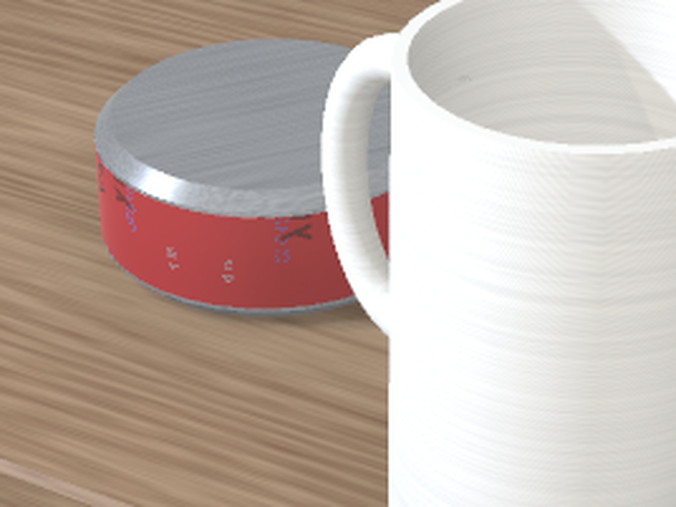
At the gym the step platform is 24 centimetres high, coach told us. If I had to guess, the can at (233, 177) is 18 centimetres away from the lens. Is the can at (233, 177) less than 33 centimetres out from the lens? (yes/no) no
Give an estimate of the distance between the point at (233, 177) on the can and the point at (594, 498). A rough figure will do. about 14 centimetres
